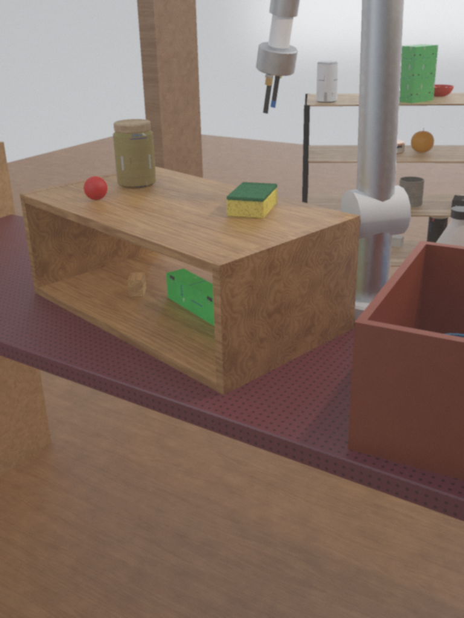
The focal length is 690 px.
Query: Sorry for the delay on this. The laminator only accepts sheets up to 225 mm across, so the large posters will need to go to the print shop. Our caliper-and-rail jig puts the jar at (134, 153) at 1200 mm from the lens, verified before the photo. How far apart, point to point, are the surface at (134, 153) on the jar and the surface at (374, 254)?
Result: 446 mm
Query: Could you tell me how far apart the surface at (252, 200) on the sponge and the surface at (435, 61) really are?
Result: 1388 mm
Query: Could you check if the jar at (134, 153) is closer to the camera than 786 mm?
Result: No
